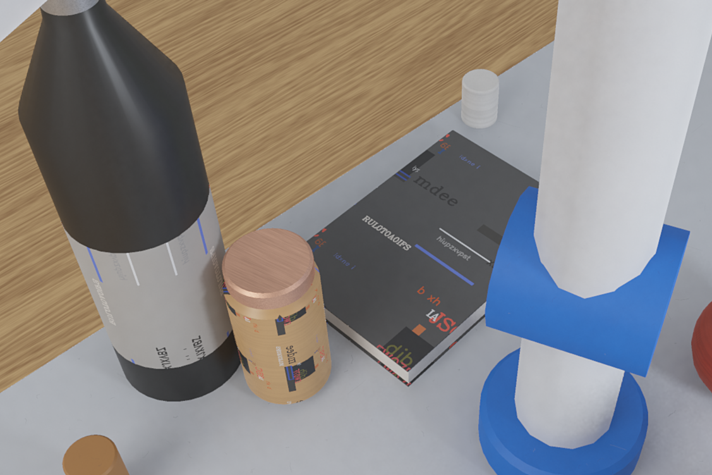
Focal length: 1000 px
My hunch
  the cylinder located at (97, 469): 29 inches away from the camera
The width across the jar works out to 2 inches.
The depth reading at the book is 29 inches.
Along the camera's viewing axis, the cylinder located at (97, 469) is 23 inches out.
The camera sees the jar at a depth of 24 inches.
